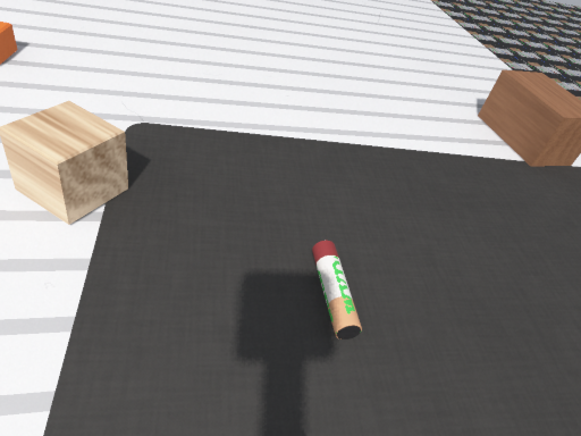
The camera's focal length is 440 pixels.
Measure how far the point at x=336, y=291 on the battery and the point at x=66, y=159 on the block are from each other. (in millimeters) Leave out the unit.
116
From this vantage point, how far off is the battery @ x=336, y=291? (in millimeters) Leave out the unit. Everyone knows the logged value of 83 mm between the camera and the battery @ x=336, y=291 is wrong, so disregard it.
177
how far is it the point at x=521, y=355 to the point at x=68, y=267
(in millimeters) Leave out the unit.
186
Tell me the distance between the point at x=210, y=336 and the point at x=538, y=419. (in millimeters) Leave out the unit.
125
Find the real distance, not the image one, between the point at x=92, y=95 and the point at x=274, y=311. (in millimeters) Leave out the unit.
180
